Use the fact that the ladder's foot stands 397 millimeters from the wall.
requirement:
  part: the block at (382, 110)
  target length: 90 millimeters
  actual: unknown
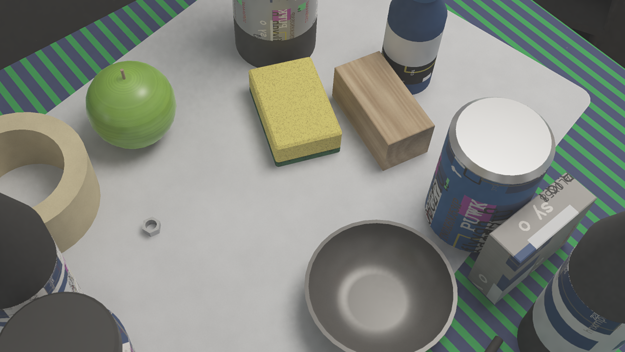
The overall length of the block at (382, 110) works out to 99 millimeters.
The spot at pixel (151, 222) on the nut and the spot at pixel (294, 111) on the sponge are 148 millimeters apart.
